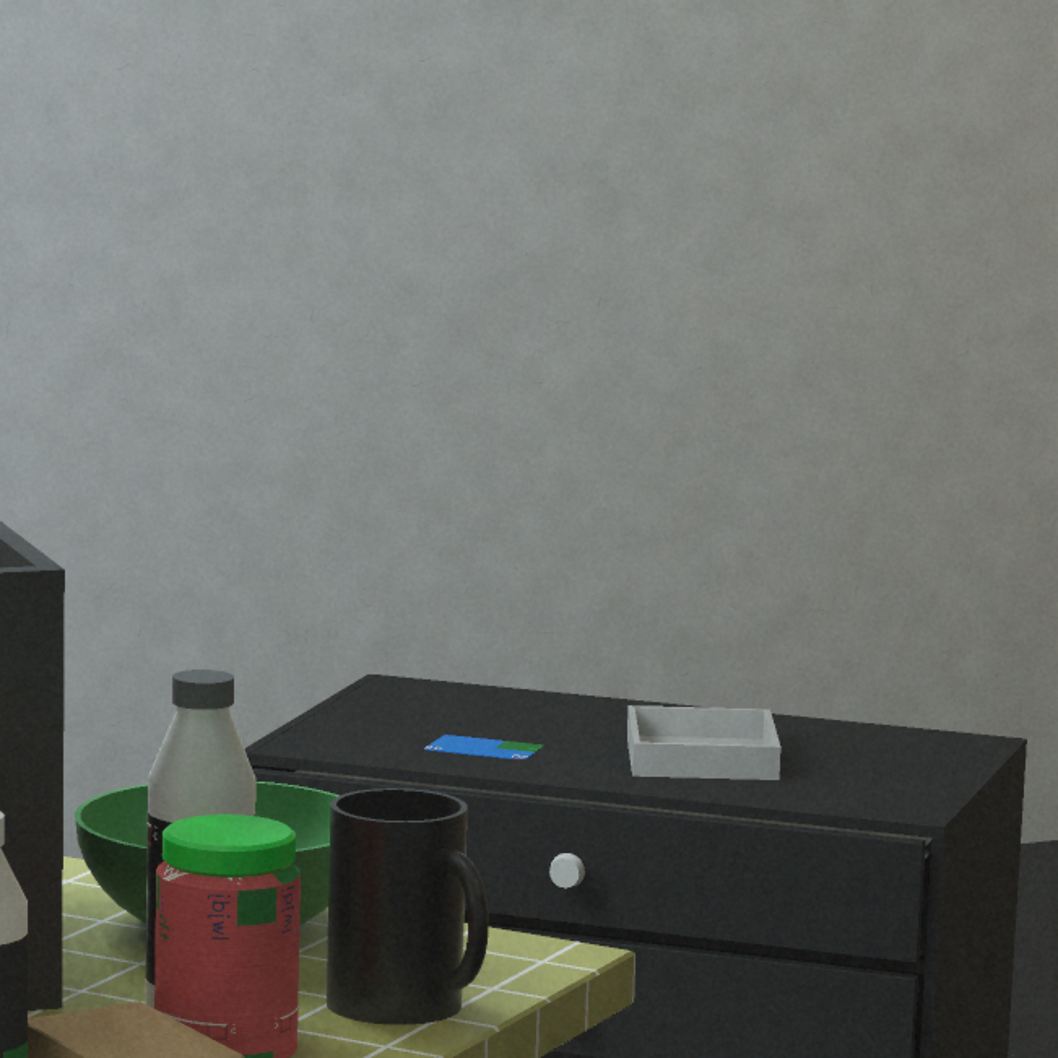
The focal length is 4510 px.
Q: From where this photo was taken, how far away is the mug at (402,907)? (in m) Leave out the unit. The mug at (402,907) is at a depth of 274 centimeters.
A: 2.74
